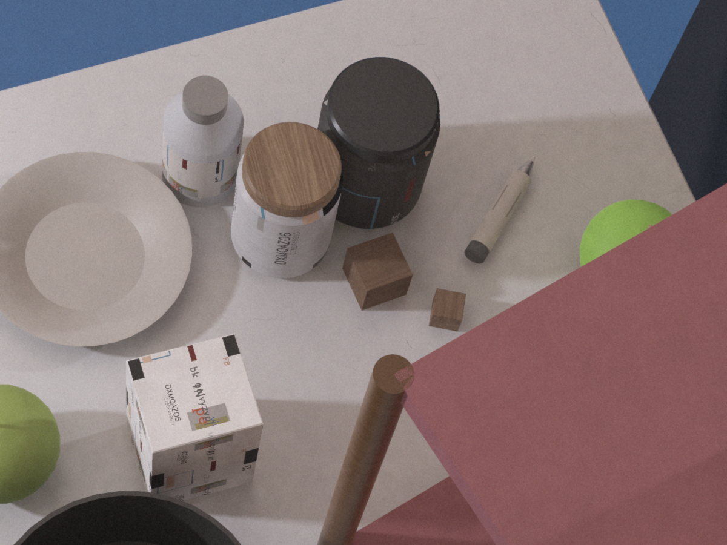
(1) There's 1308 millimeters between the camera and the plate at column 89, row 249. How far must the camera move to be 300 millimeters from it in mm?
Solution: 1008 millimeters
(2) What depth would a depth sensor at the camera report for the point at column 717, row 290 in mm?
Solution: 985 millimeters
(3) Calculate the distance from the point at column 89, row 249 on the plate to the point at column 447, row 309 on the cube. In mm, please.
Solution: 250 millimeters
